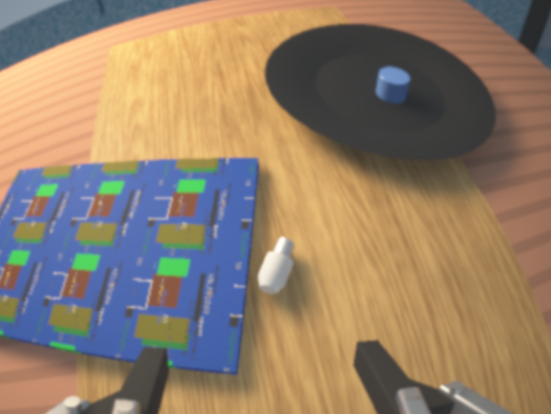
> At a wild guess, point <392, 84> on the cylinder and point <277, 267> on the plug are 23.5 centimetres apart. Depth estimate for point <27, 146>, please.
Maybe 32.3 centimetres.
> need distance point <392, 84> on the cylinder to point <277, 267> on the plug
Roughly 20.5 centimetres in a straight line.
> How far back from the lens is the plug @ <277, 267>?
Roughly 21.3 centimetres.
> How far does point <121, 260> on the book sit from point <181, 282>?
Estimated: 4.8 centimetres.
